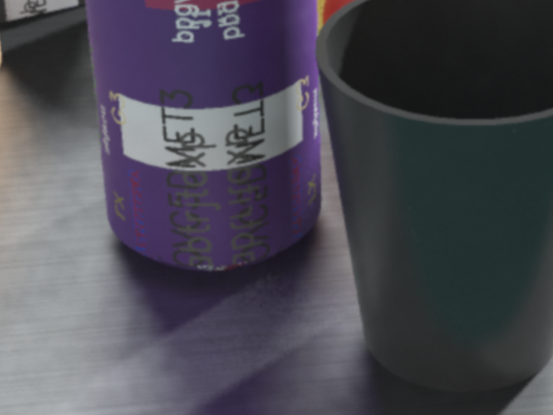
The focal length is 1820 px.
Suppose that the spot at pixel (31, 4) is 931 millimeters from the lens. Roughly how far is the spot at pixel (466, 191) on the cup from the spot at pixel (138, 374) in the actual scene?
156 millimeters
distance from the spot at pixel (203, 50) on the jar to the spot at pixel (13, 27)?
Straight line: 271 millimeters.
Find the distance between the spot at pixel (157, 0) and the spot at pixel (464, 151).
It comes to 140 millimeters.
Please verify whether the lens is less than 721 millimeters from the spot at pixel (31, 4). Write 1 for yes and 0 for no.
0
